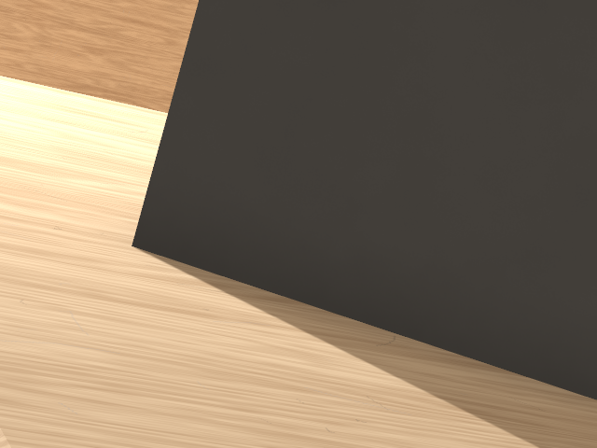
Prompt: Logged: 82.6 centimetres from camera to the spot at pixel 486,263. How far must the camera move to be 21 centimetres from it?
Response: 61.6 centimetres

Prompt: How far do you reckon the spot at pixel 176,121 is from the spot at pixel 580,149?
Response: around 17.6 centimetres

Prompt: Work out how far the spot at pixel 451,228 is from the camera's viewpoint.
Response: around 82.7 centimetres

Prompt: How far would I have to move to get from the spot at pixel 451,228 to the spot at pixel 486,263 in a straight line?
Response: around 2.1 centimetres

